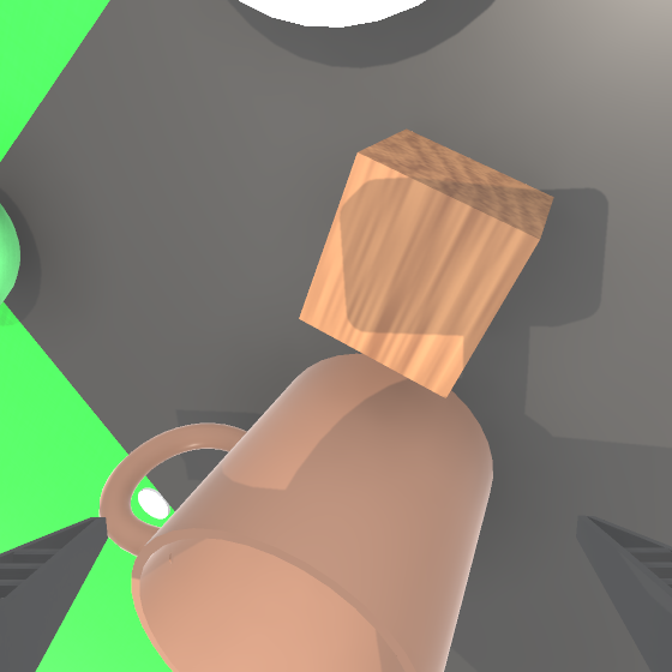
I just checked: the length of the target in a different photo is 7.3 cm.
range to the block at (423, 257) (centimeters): 14.1
